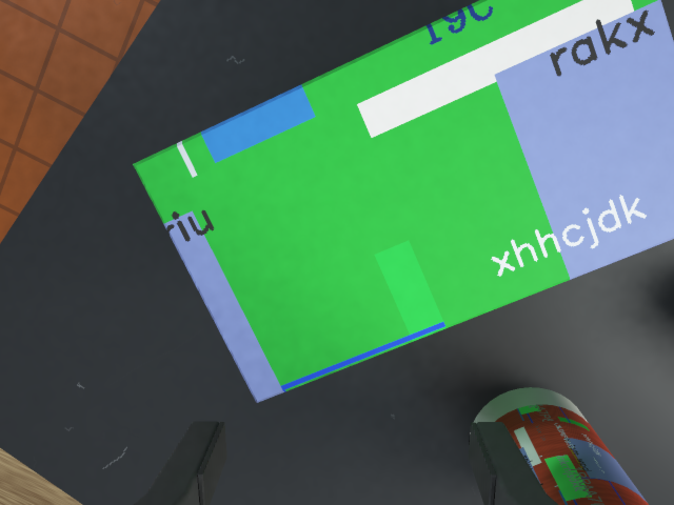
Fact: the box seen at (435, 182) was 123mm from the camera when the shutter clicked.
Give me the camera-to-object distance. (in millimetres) 123mm from the camera.
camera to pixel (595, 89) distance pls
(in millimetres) That's 116mm.
